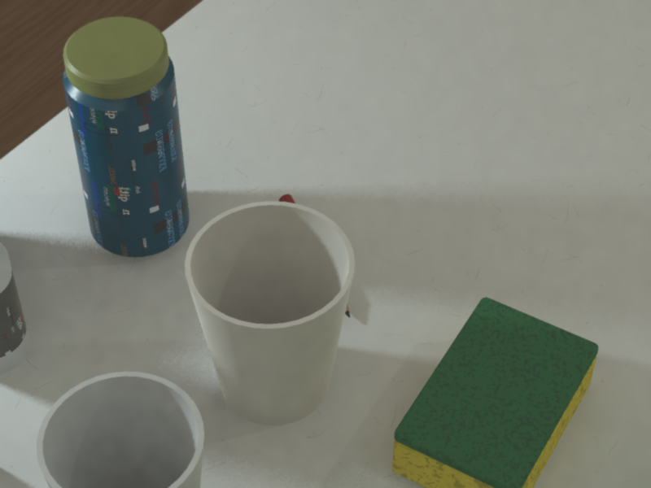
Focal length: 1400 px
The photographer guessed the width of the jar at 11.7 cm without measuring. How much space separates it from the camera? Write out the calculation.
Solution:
True span ~ 6.3 cm
Opposite edges: (75, 146), (179, 127)
Span in pixels = sqrt((179 - 75)**2 + (146 - 127)**2) = 106 px
Distance from the camera = focal length * true span / span in pixels = 1400 * 6.3 / 106 = 83.2 cm
